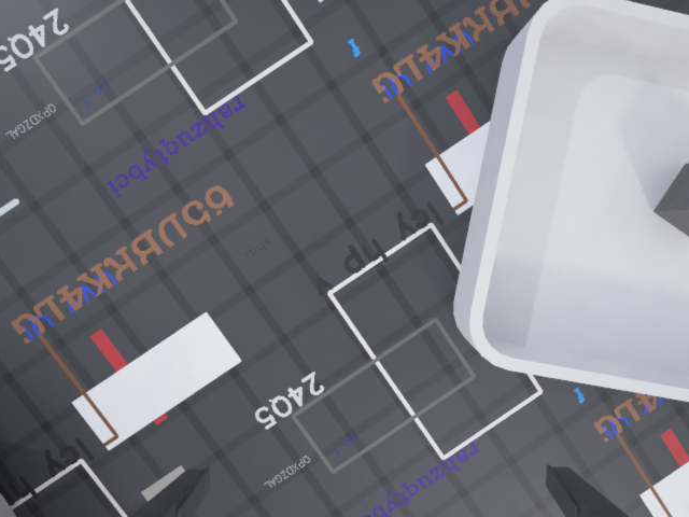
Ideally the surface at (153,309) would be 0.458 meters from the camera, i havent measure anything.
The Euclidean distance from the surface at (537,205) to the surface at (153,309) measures 0.205 meters.
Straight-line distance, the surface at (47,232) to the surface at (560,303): 0.264 meters.
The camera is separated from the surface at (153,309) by 0.257 meters.
